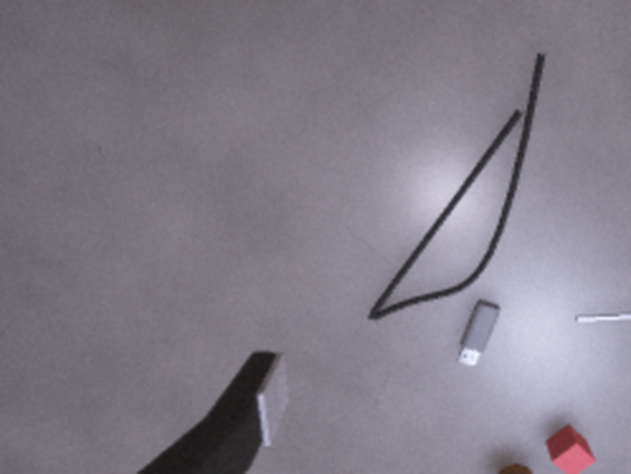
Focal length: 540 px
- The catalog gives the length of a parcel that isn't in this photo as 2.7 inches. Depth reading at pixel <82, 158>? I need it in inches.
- ~13.9 inches
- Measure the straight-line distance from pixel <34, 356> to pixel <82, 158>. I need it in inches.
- ~5.6 inches
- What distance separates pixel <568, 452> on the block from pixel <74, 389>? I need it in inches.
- ~13.4 inches
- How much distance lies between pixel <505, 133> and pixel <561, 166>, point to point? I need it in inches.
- ~1.6 inches
